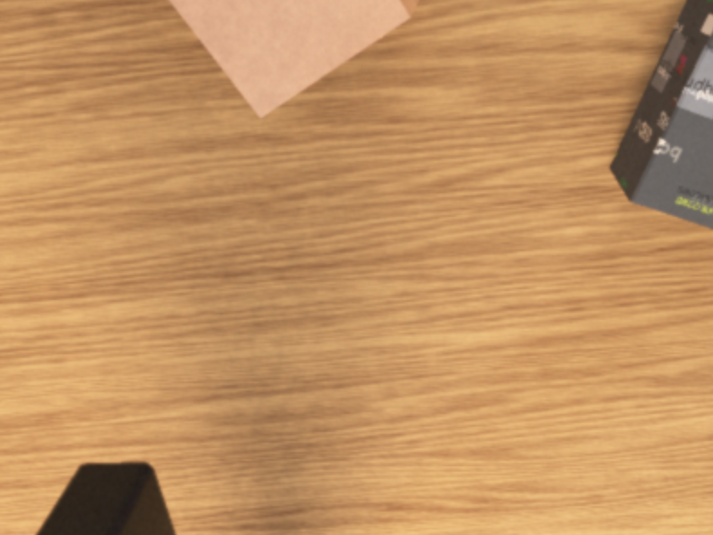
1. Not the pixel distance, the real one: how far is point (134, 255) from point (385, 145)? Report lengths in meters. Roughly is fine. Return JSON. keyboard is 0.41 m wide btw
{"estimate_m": 0.1}
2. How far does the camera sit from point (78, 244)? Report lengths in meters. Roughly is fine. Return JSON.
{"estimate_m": 0.26}
